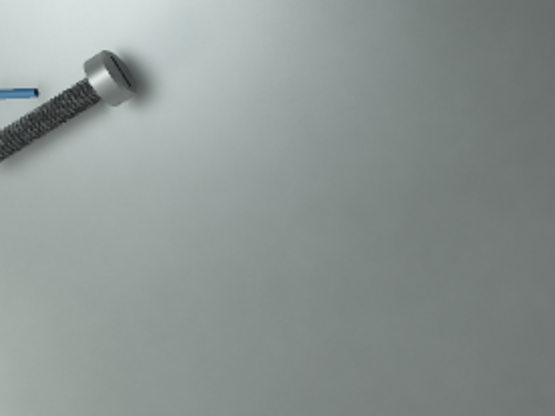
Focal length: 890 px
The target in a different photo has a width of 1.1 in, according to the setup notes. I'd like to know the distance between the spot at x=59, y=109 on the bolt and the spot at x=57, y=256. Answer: 2.4 in
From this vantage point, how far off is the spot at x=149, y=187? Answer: 14.1 in
